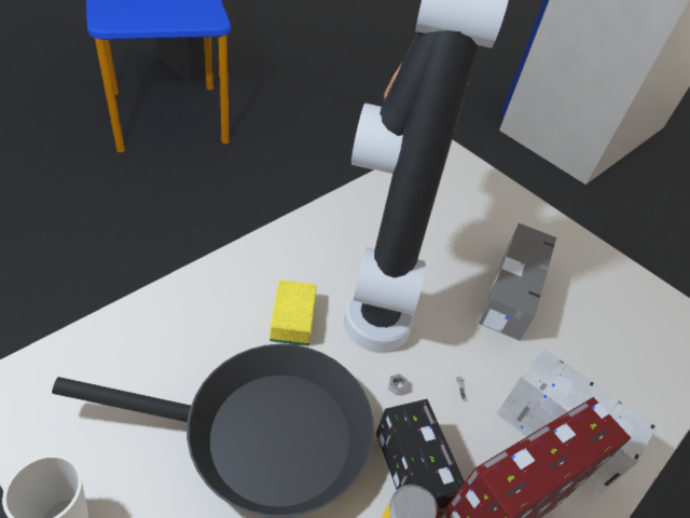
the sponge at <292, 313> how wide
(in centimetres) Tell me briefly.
Around 6 cm across.
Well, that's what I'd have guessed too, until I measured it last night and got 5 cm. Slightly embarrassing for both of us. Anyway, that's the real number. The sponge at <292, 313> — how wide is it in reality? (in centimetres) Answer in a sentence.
No need to estimate: it's 5 cm.
